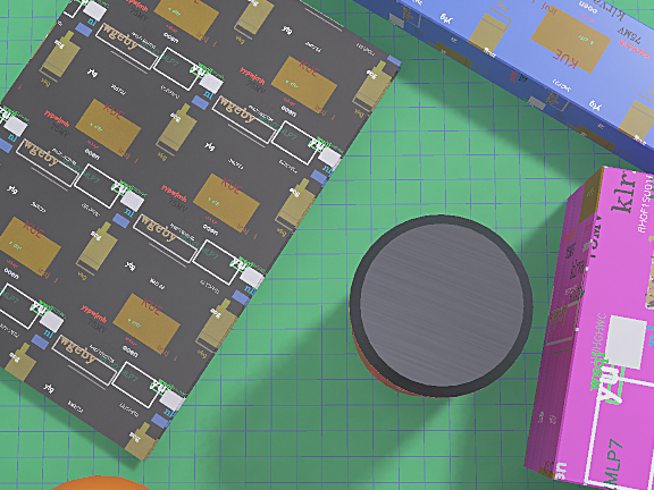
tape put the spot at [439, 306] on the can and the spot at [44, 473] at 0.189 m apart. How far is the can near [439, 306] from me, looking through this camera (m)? ~0.344 m
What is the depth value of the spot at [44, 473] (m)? ~0.444 m
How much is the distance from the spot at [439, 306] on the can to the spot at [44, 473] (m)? 0.189 m
